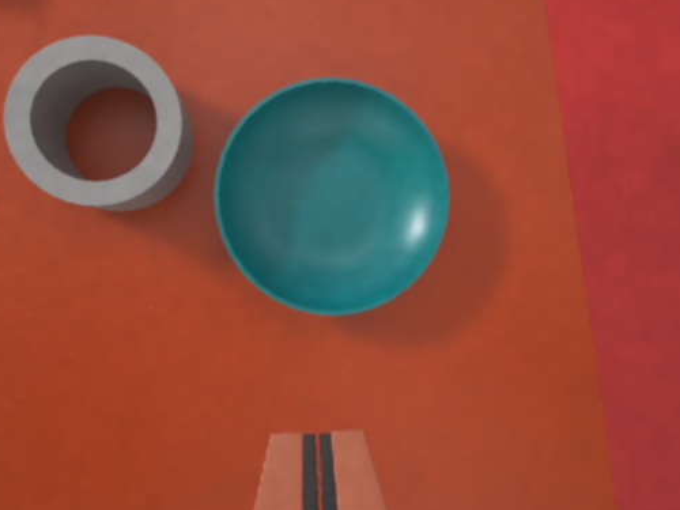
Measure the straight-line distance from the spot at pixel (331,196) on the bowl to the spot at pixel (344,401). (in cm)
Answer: I'd say 15.9 cm.
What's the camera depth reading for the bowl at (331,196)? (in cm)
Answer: The bowl at (331,196) sits about 33.2 cm away.
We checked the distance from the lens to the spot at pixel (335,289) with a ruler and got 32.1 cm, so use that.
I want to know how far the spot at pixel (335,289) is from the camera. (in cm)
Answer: The answer is 32.1 cm.
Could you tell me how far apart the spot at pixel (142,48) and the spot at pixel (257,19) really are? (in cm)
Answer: 8.9 cm
